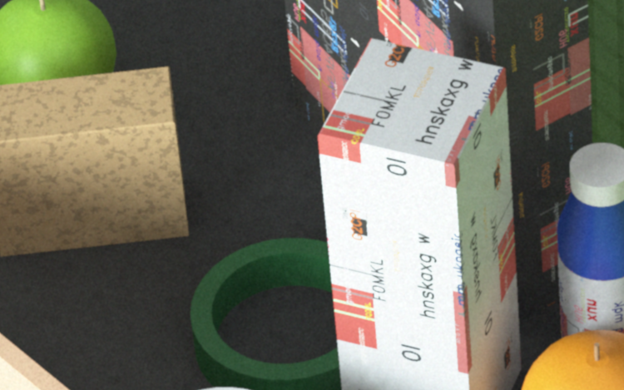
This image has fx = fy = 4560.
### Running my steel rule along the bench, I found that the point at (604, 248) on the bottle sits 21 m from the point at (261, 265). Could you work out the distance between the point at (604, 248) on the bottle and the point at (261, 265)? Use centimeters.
About 21 centimeters, going by the photo. Is 21 m a typo?

